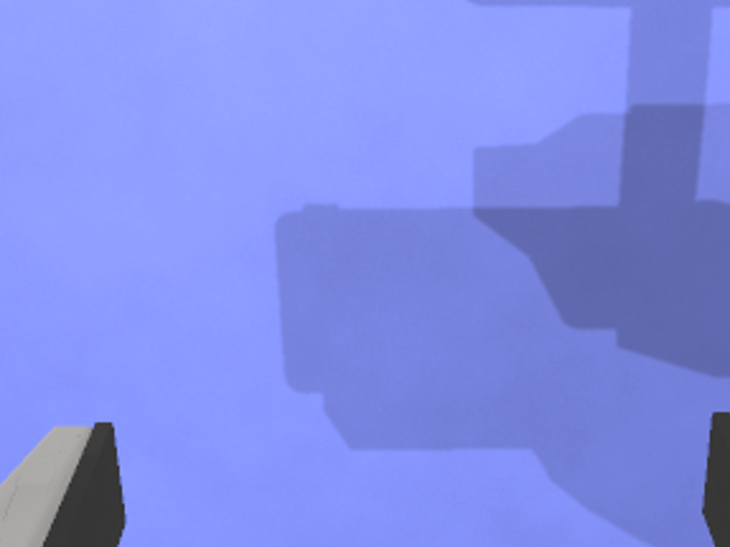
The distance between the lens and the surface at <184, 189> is 299mm.
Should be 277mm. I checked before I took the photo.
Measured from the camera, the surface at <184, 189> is 277mm away.
